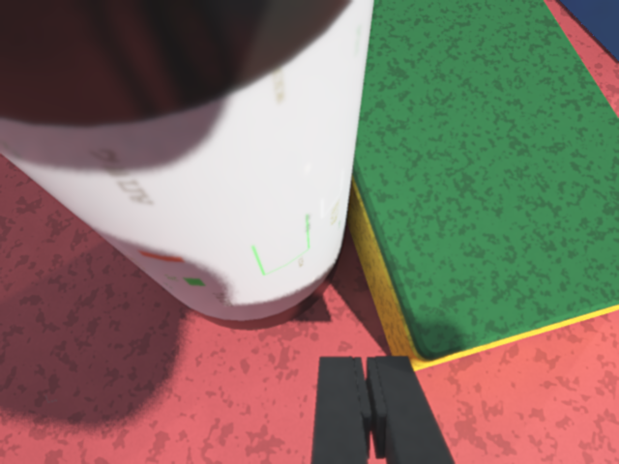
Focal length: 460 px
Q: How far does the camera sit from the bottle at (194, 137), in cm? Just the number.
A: 4.2
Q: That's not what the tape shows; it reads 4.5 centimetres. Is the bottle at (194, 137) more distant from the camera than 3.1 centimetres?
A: Yes
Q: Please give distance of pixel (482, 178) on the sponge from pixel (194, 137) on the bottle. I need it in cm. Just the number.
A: 8.6
